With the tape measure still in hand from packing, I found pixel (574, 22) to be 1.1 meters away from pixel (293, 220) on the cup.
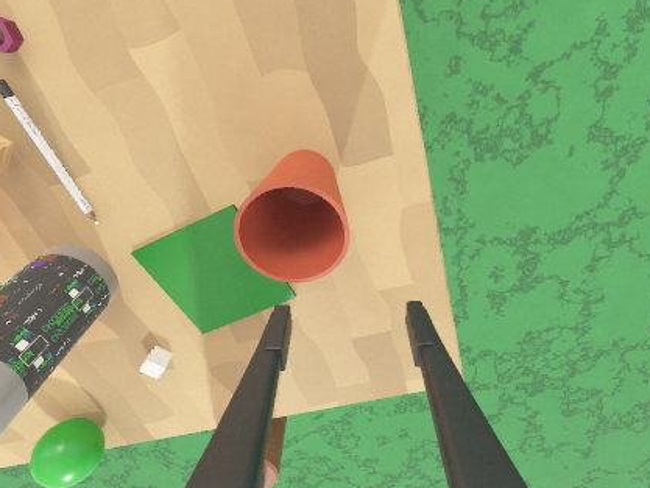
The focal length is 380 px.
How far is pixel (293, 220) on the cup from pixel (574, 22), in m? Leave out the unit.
1.1
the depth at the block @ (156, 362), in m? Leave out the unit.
0.5
